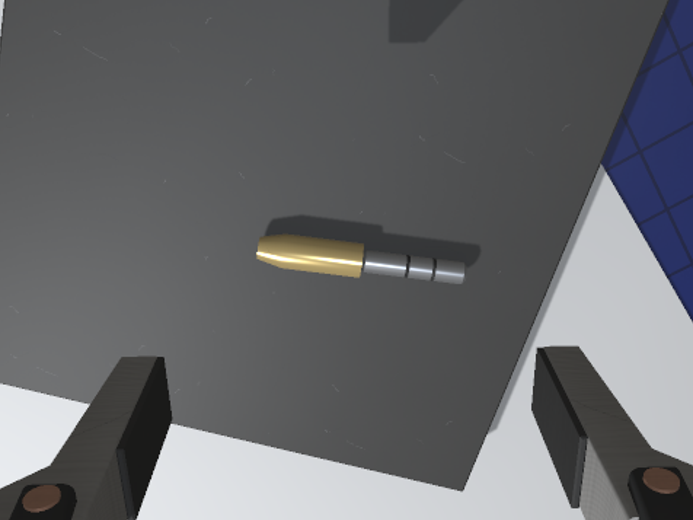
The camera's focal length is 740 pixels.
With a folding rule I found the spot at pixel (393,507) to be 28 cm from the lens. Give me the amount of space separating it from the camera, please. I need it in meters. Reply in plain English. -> In camera coordinates, the spot at pixel (393,507) has a depth of 0.28 m.
